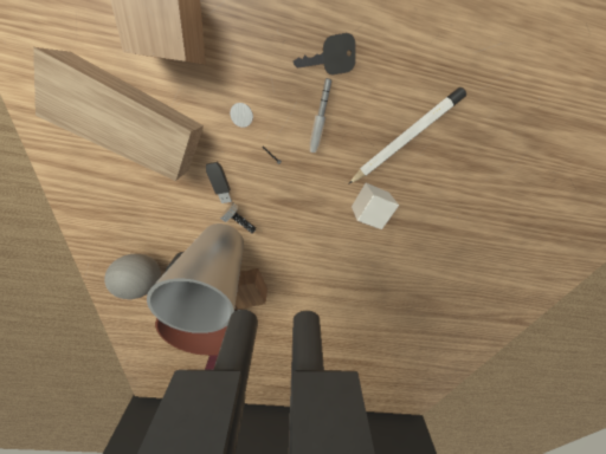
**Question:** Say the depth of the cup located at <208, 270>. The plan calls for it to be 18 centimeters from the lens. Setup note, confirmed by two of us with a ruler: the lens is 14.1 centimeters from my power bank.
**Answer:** About 20.6 centimeters.

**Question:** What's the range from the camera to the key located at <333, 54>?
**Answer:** About 19.1 centimeters.

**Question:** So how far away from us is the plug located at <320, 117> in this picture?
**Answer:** About 21 centimeters.

